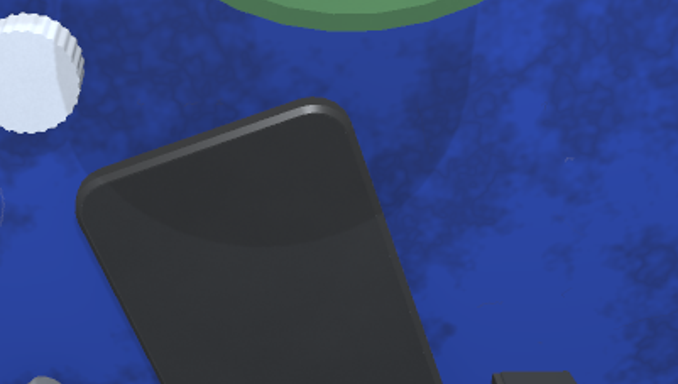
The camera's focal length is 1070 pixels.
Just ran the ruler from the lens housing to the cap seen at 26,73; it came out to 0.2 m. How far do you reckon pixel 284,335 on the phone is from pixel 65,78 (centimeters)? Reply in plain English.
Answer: It comes to 7.8 cm.
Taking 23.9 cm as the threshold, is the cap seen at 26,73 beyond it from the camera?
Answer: no
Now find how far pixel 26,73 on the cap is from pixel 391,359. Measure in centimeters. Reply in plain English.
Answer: Straight line: 10.5 cm.
